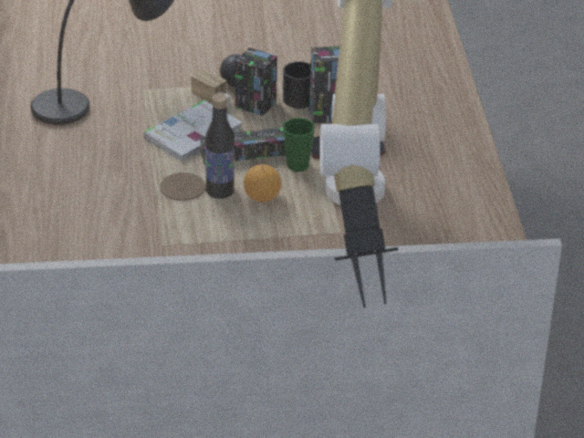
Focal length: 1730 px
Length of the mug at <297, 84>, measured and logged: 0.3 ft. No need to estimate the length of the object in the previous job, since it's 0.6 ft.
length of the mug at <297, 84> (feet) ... 0.3
